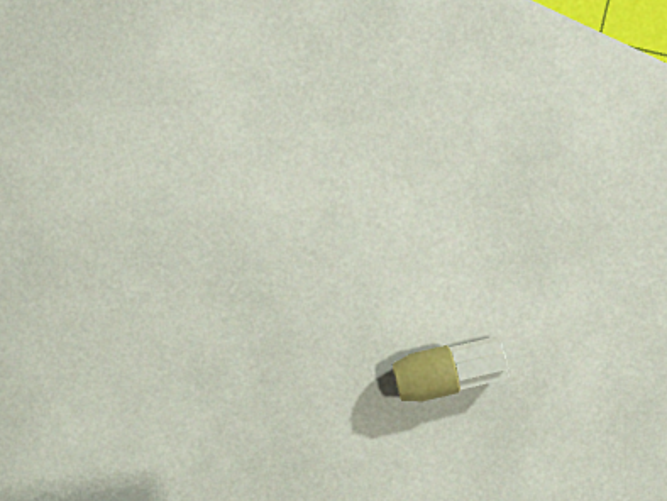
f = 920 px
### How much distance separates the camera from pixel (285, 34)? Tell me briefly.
Close to 27 cm.

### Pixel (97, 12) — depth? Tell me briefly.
27 cm.

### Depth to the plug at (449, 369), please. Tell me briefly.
27 cm from the camera.

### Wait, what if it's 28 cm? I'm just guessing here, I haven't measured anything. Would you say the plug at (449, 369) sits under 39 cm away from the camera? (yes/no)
yes

